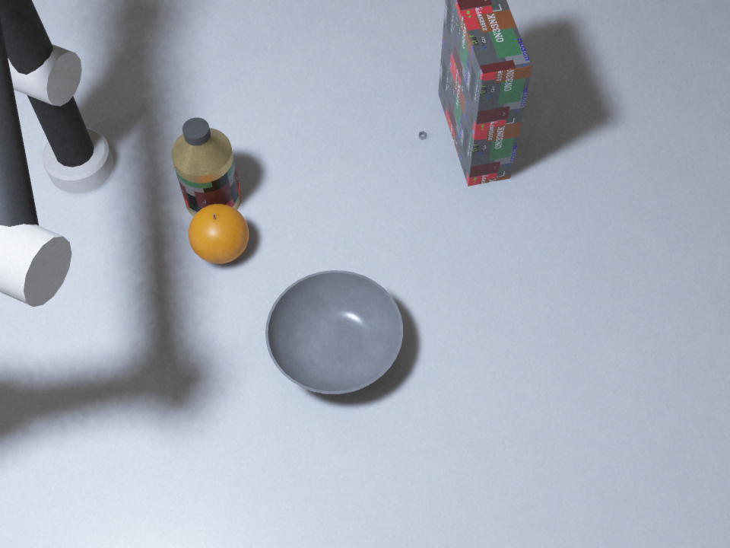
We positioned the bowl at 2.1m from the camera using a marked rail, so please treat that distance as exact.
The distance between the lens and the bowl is 2.1m.
